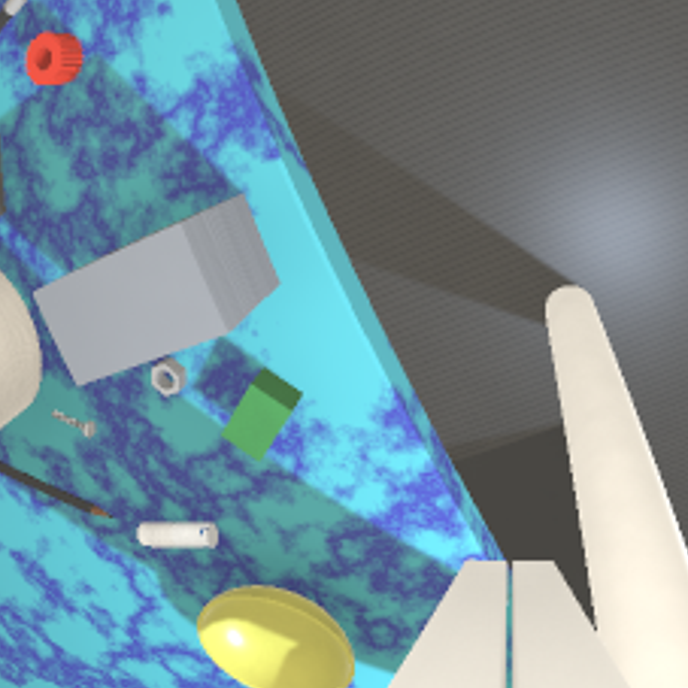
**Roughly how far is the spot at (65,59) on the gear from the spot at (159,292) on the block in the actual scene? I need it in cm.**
Somewhere around 12.9 cm.

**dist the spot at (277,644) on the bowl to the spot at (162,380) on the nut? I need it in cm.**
Roughly 19.2 cm in a straight line.

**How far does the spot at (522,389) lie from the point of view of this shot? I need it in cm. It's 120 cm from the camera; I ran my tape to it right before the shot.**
Depth: 120 cm.

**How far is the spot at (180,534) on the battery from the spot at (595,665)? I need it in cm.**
Straight line: 33 cm.

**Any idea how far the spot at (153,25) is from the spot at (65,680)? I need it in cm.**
It comes to 53.6 cm.

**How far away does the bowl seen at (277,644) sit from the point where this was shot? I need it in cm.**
The depth is 39.9 cm.

